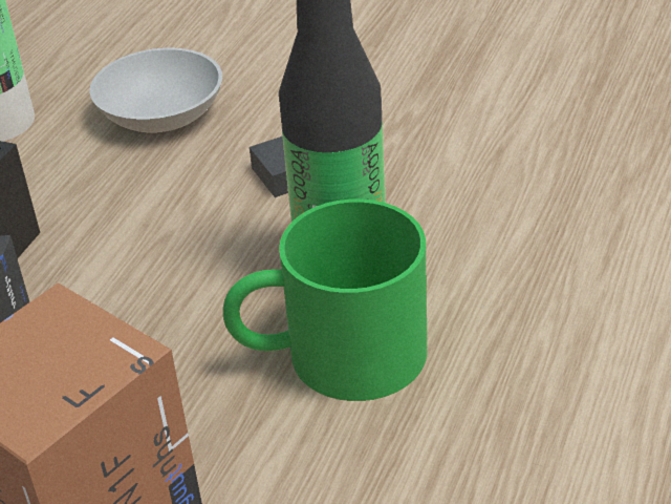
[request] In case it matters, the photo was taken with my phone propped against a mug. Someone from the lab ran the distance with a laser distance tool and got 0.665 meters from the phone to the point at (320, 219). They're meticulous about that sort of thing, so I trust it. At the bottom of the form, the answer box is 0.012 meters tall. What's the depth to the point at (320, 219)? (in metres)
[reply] 0.665 meters
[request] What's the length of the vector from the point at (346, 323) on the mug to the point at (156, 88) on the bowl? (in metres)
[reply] 0.352 meters
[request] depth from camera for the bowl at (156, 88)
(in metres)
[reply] 0.903 meters
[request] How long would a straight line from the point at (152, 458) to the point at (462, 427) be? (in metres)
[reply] 0.225 meters
